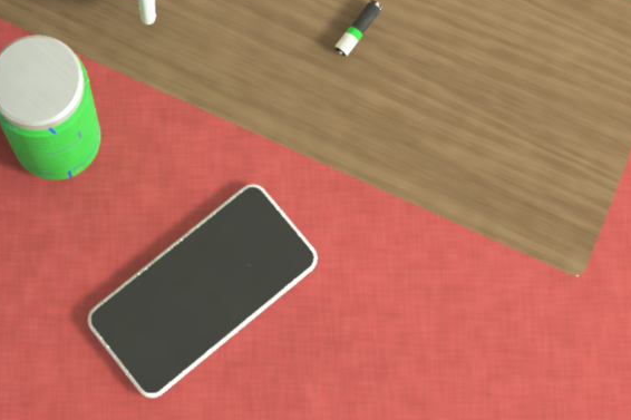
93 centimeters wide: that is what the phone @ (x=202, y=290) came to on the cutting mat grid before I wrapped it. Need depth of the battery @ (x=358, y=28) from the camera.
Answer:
103.4 centimeters
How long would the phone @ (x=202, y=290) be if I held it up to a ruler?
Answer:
14.9 centimeters
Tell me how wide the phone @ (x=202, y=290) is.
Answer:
About 7.2 centimeters, going by the photo. Is 93 centimeters a typo?
